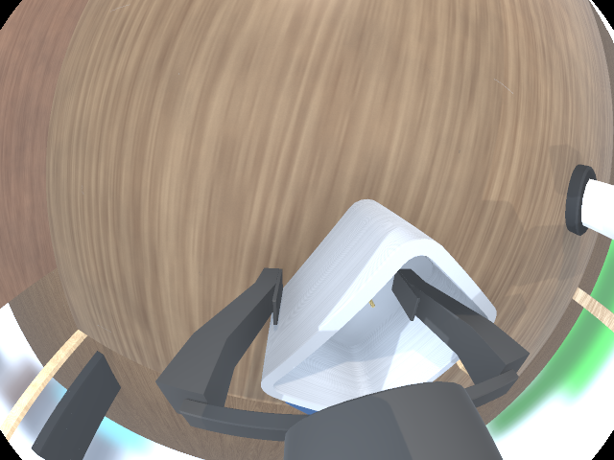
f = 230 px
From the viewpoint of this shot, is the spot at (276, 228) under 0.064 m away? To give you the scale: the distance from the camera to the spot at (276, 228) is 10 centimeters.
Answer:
no
